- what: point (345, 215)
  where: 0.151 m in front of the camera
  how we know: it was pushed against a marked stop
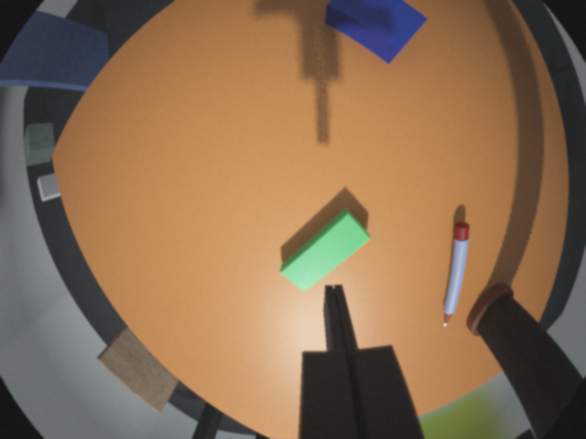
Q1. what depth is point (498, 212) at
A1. 0.148 m.

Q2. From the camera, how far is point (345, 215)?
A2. 0.151 m.

